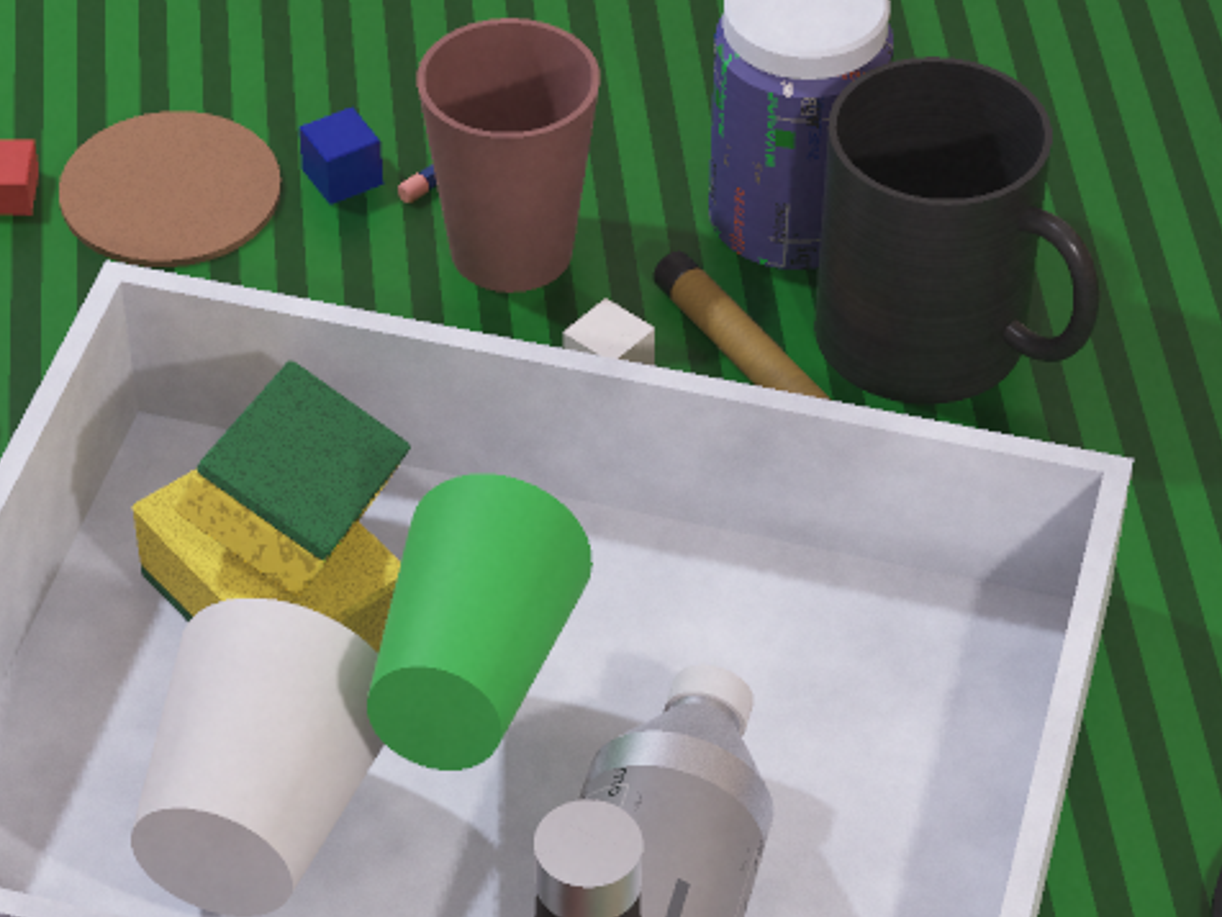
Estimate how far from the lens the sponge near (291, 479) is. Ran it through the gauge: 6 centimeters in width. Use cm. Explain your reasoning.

Physical size = 6.0 cm (from the question)
Endpoints: (226, 430), (355, 522)
Size in pixels = √((355 - 226)² + (522 - 430)²) = 158 px
Focal length ≈ 3430 px
Depth = focal length · physical size / size in pixels = 3430 · 6.0 / 158 = 130.3 cm
